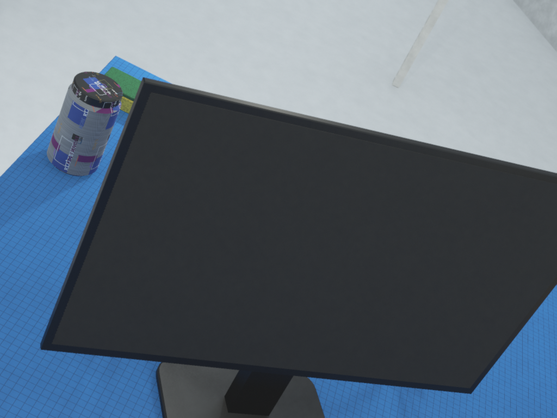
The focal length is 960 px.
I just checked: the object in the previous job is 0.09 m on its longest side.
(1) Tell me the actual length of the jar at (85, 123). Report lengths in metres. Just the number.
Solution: 0.15
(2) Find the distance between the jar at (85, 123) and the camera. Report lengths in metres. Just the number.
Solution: 1.36
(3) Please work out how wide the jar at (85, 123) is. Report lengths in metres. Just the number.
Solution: 0.08
